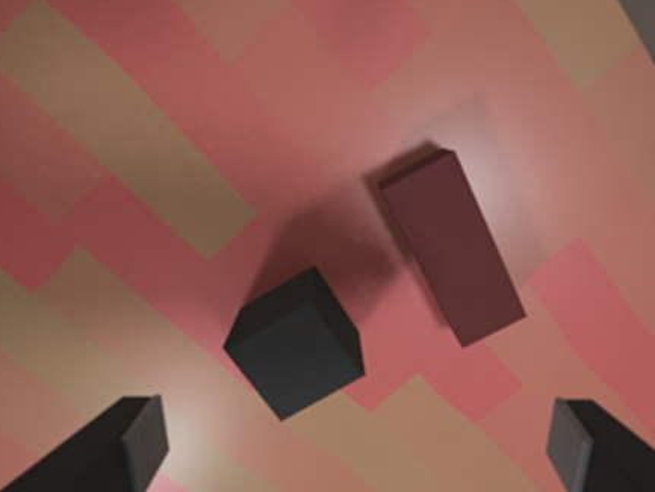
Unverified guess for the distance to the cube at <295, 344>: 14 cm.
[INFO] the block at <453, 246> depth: 17 cm
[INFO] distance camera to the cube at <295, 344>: 16 cm
